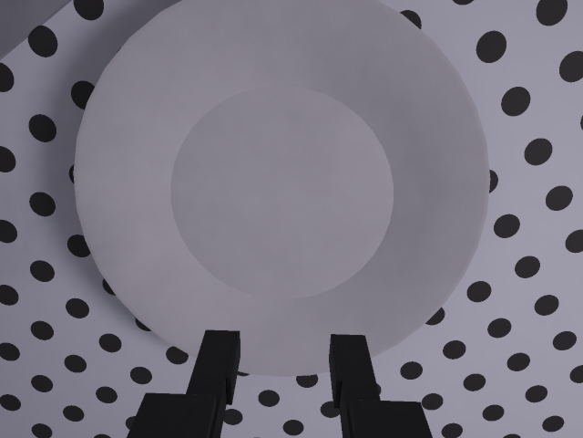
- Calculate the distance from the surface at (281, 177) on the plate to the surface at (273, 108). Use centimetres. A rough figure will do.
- My estimate is 4 centimeters.
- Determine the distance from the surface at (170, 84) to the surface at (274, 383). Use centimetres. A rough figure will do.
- My estimate is 23 centimeters.
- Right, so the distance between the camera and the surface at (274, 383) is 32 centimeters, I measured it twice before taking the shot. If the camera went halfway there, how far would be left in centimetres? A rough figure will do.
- It works out to 16 centimeters.
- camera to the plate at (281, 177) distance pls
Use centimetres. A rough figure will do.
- Depth: 26 centimeters.
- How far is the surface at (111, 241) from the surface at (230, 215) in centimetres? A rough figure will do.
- I get 8 centimeters.
